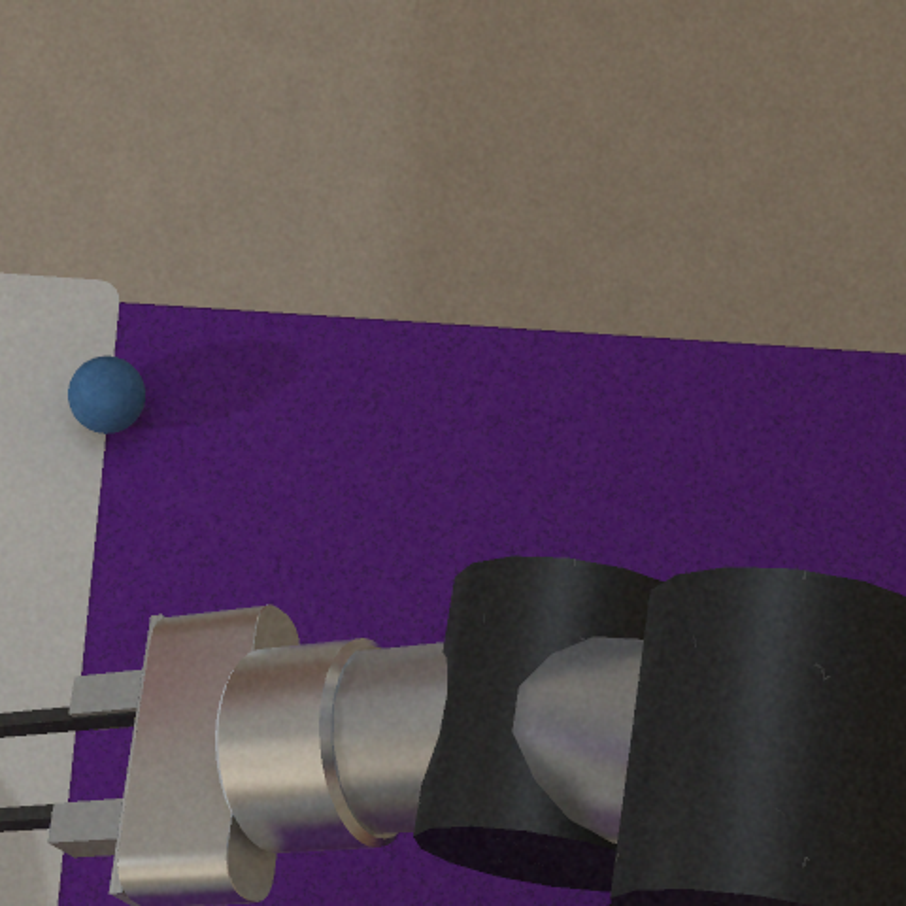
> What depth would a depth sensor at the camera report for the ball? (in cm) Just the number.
120
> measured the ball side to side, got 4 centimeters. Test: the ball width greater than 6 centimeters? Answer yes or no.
No
